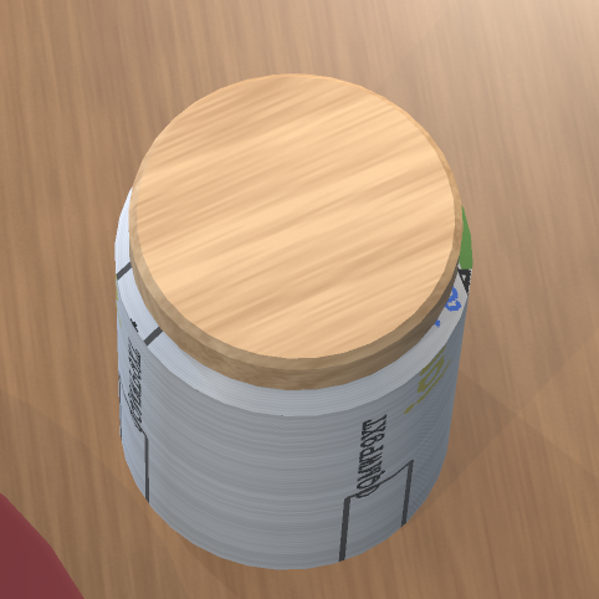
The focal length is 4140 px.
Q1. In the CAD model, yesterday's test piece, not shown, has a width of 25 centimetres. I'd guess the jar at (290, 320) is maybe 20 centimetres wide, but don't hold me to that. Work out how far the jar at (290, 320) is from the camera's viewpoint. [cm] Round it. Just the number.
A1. 97

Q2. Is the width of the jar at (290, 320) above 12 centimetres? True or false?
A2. False

